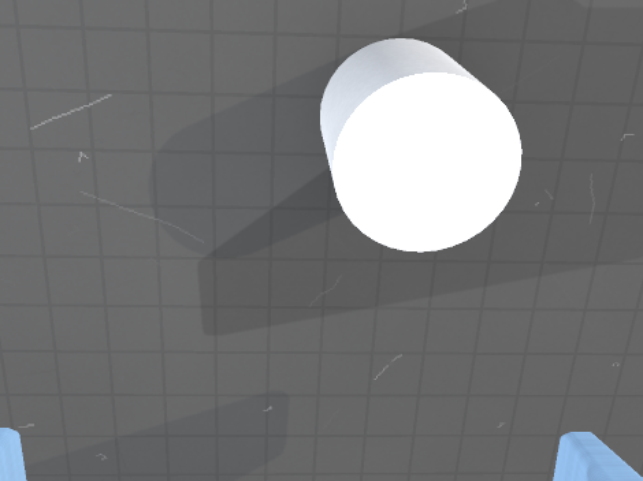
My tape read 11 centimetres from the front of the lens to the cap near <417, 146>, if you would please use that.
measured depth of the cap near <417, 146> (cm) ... 11
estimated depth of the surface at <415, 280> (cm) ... 15.5
